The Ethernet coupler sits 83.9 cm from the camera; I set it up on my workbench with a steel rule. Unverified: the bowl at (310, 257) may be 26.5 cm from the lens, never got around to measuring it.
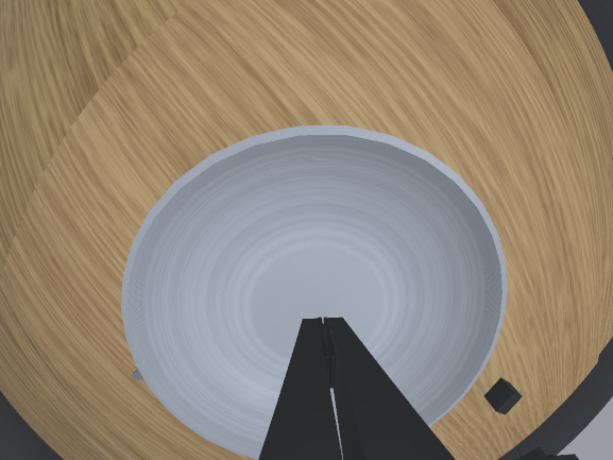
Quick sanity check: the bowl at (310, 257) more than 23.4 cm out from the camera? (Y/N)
N

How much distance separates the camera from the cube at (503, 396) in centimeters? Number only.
14.5

